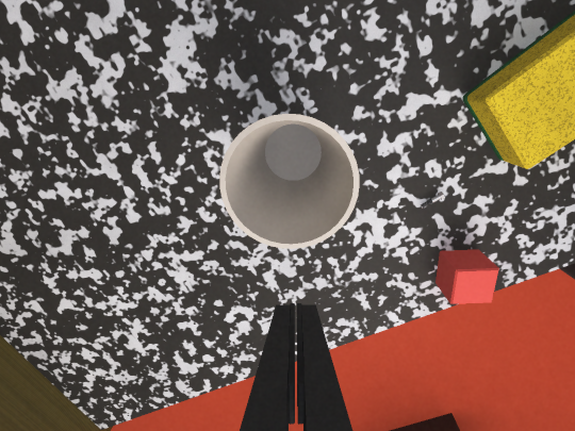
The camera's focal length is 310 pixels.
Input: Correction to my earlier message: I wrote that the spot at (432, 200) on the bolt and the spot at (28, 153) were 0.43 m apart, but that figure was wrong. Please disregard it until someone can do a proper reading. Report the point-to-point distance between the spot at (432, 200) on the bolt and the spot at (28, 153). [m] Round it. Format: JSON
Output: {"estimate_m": 0.34}
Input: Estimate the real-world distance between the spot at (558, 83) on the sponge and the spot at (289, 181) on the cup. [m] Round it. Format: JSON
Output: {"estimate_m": 0.19}
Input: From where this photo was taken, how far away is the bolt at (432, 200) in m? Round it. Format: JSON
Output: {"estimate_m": 0.26}
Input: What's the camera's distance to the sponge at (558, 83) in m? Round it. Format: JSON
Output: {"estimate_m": 0.19}
